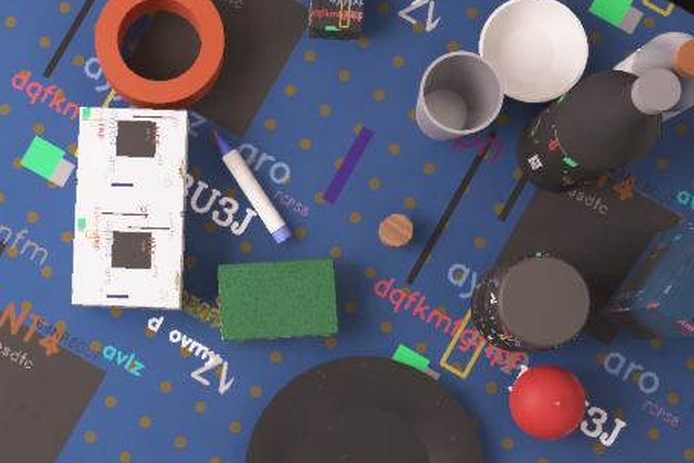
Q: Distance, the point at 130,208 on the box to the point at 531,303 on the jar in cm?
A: Roughly 35 cm.
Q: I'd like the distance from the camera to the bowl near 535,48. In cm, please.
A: Roughly 130.1 cm.
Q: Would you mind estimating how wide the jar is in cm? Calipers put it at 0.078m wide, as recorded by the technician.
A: 7.8 cm.
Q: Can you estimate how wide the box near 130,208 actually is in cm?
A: Roughly 9.3 cm.
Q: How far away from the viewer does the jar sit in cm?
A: Roughly 116.4 cm.
